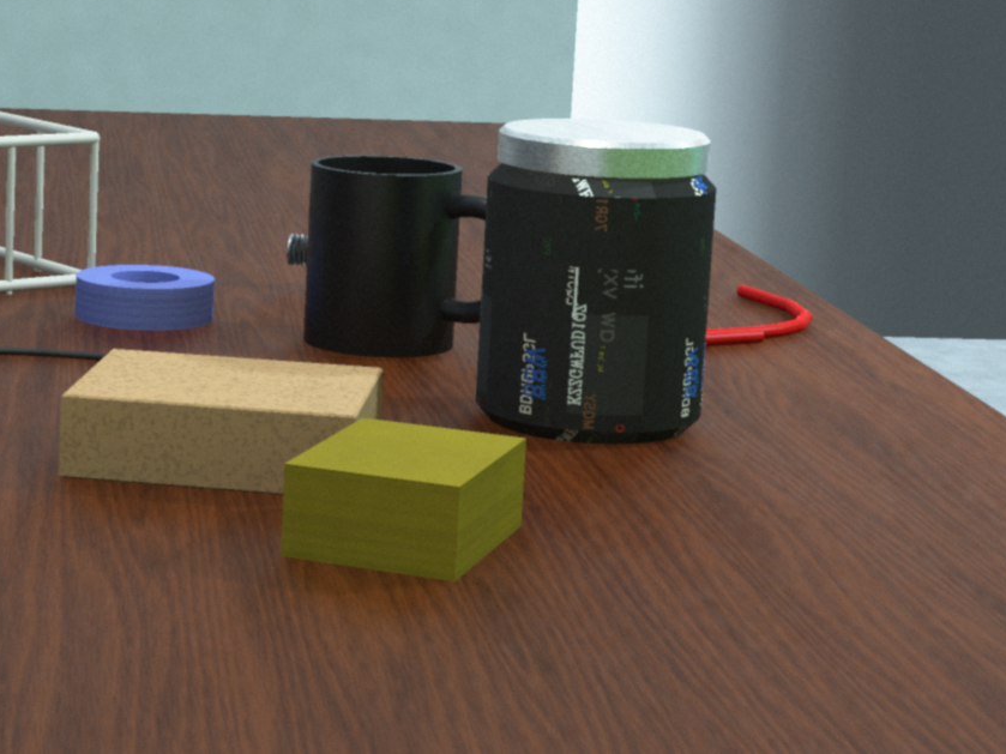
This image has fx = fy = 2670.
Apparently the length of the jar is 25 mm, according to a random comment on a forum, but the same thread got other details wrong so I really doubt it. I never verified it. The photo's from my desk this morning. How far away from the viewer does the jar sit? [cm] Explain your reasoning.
Physical size ≈ 12.5 cm
Opposite edges: (585, 443), (605, 120)
Size in the image = √((605 - 585)² + (443 - 120)²) = 324 px
Depth = focal length · physical size / size in the image = 2670 · 12.5 / 324 = 103.0 cm
